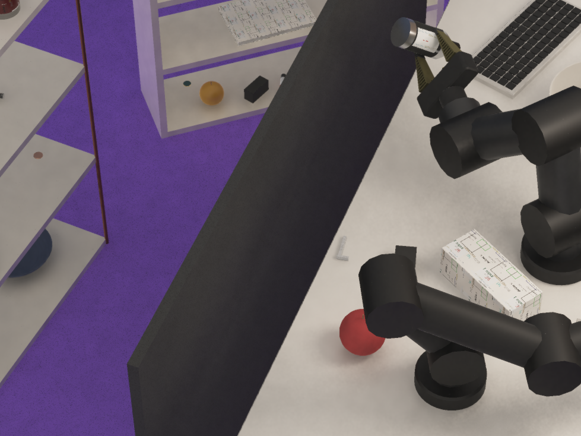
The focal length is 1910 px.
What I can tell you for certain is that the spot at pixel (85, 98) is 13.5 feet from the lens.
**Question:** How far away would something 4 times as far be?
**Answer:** Going by the figure you gave, it's 54 feet.

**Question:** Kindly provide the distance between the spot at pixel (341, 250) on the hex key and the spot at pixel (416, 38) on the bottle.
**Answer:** 1.1 feet

